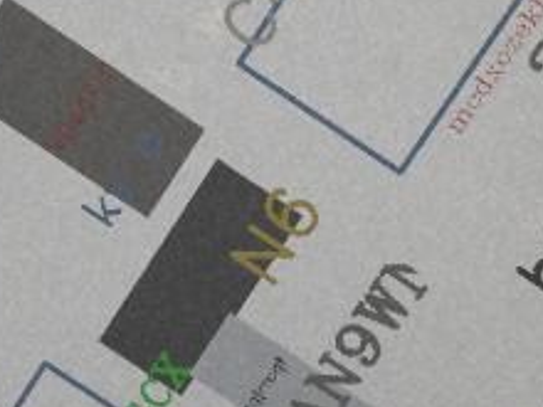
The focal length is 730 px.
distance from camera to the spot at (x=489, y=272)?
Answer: About 19.8 cm
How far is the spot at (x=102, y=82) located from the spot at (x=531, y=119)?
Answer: About 11.9 cm
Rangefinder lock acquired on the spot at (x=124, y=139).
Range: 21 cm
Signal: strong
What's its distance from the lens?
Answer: 21 cm
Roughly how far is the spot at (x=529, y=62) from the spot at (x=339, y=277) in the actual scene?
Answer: About 7.9 cm
